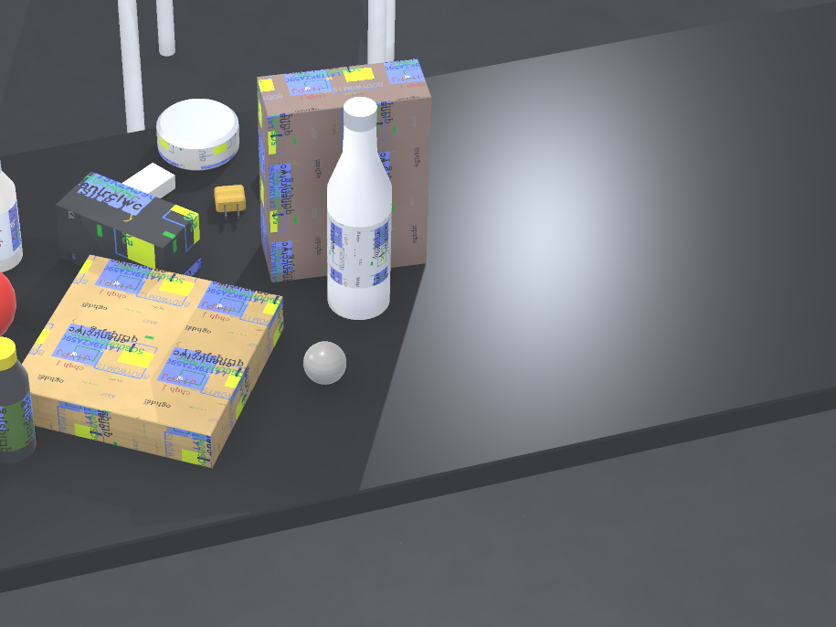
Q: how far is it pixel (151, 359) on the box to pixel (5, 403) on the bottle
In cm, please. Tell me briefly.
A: approx 16 cm
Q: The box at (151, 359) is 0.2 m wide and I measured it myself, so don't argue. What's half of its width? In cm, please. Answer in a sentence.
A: It works out to 10 cm.
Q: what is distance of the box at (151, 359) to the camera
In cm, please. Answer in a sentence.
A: The depth is 213 cm.
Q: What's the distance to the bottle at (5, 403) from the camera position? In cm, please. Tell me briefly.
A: 205 cm from the camera.
